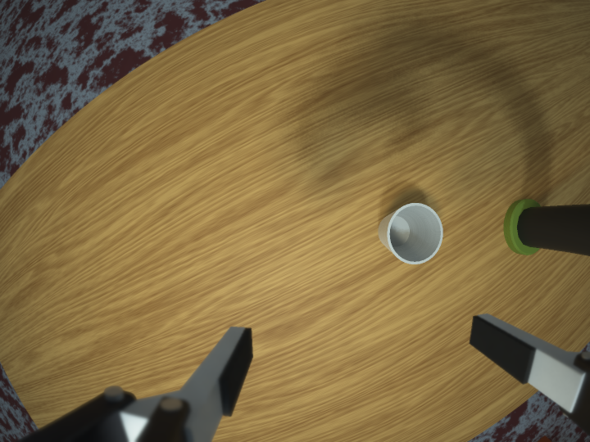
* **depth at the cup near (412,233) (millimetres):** 378
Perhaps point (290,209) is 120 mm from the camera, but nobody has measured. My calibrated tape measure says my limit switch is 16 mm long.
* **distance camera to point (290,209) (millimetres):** 396
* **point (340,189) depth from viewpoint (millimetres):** 394
